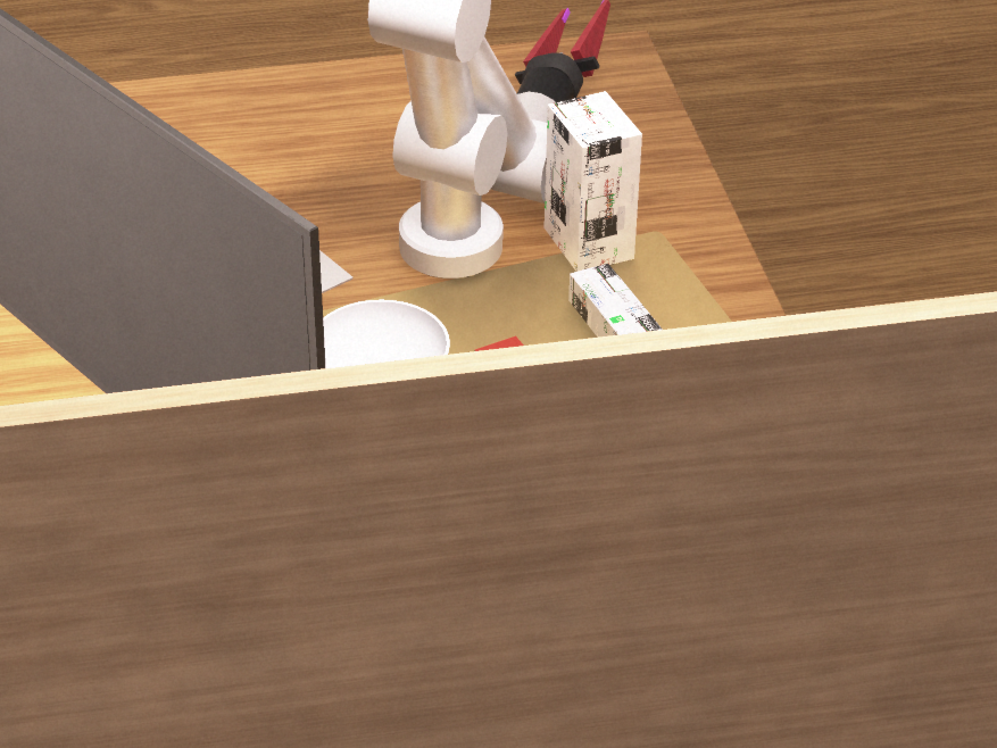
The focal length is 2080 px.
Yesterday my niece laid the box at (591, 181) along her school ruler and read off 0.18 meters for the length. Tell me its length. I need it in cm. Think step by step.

Real size ≈ 18.0 cm, as given
Answer: 18.0 cm
